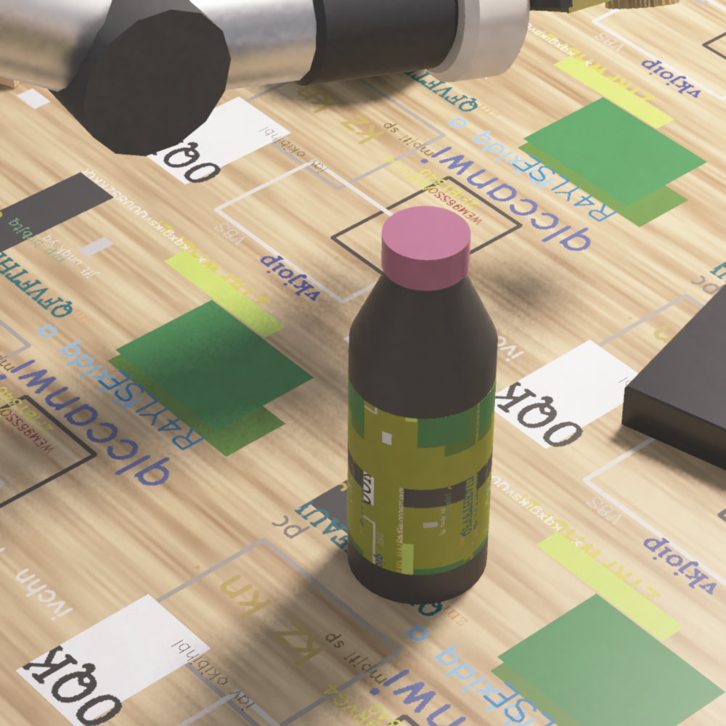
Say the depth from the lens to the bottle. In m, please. about 0.99 m
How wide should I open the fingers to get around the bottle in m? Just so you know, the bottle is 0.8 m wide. That 0.8 m doesn't fit this picture. I'd estimate 0.051 m.
